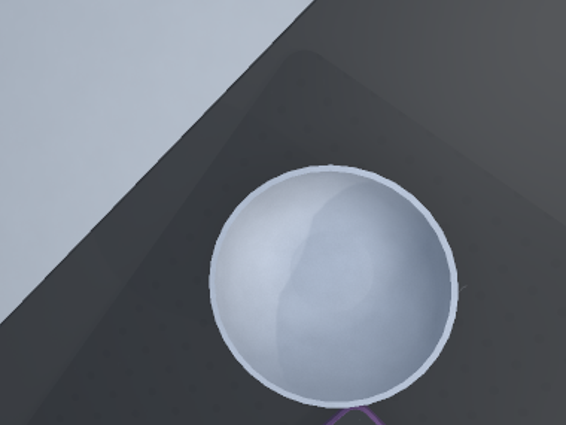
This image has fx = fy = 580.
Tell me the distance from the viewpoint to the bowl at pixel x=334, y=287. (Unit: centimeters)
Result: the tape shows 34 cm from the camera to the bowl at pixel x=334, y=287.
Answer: 34
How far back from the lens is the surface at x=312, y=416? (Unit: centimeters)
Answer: 35
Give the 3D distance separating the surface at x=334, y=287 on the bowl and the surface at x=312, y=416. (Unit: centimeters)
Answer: 8
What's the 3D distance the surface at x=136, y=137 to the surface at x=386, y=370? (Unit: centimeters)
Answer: 93
